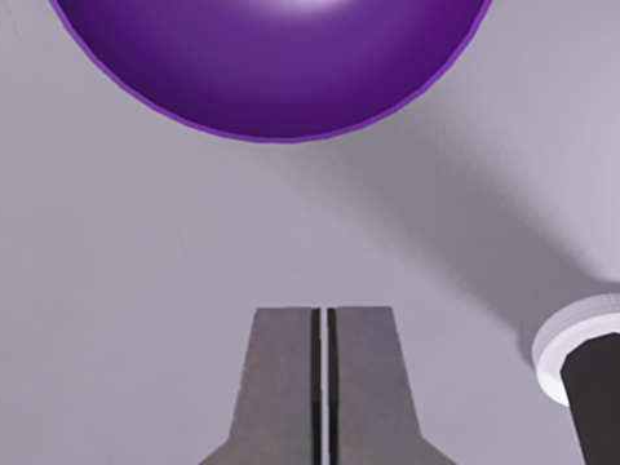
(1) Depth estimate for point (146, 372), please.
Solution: 54.5 cm
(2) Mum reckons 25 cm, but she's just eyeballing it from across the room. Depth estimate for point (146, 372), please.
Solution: 54.5 cm
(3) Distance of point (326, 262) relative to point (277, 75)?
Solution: 13.9 cm
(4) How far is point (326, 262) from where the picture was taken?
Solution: 48.2 cm
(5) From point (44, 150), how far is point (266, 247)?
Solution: 13.3 cm
